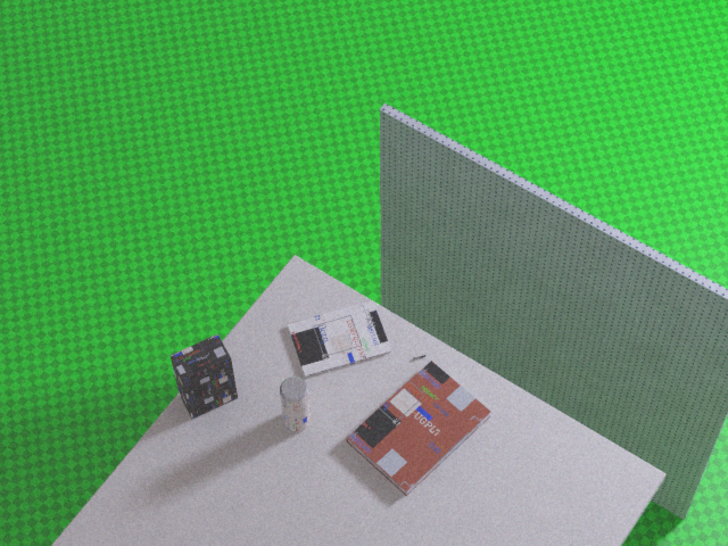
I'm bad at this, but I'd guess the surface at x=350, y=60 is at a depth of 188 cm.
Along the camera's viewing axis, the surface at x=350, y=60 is 467 cm out.
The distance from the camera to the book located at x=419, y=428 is 309 cm.
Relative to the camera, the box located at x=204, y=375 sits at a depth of 301 cm.
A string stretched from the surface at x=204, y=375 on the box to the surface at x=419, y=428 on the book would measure 42 cm.
